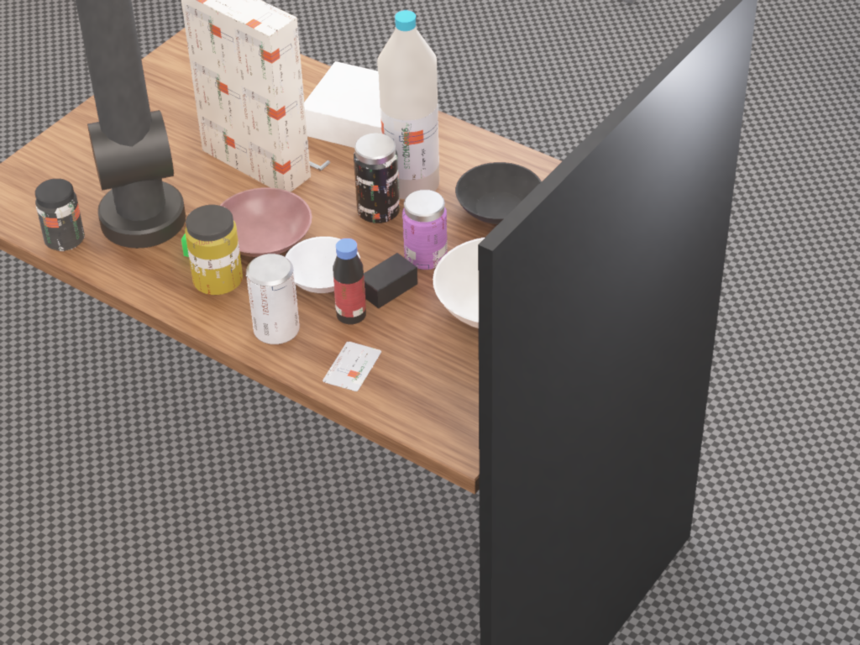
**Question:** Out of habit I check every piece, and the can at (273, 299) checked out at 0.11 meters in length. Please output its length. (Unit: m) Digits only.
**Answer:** 0.11

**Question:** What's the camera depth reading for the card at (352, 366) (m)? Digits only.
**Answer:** 2.11

